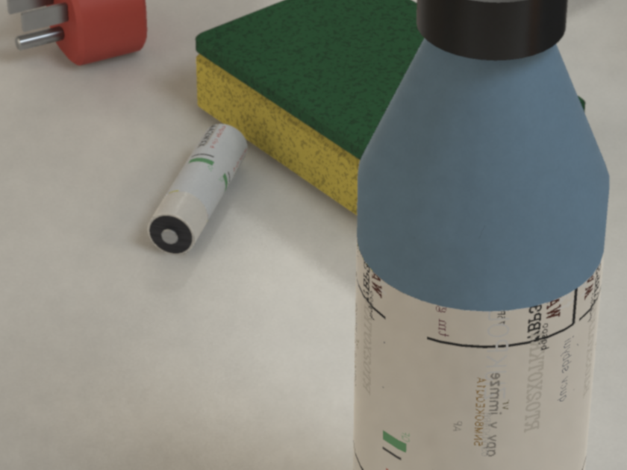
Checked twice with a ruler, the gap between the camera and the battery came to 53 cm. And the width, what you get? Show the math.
Depth ≈ 53.0 cm (from the question)
Endpoints: (177, 176), (218, 201)
Apparent span = √((218 − 177)² + (201 − 176)²) = 48 px
Focal length ≈ 2280 px
True span = depth × apparent span ÷ focal length = 53.0 × 48 ÷ 2280 = 1.1 cm
